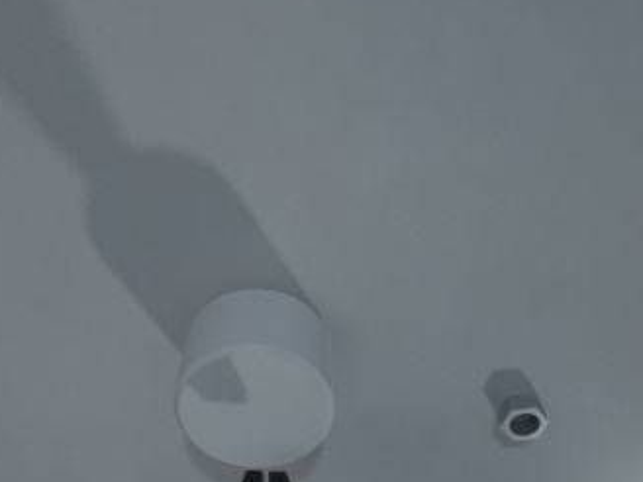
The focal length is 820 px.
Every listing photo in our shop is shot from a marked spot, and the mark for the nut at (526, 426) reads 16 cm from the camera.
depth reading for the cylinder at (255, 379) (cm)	13
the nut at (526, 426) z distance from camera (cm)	16
